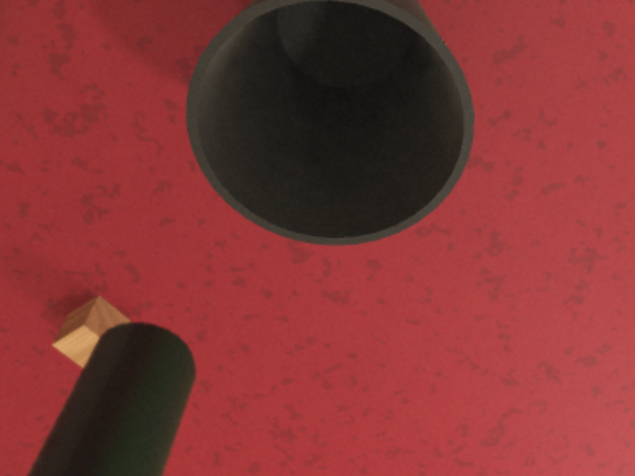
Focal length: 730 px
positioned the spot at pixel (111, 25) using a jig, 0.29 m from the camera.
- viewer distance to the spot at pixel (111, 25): 0.29 m
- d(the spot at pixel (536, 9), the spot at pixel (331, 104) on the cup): 0.088 m
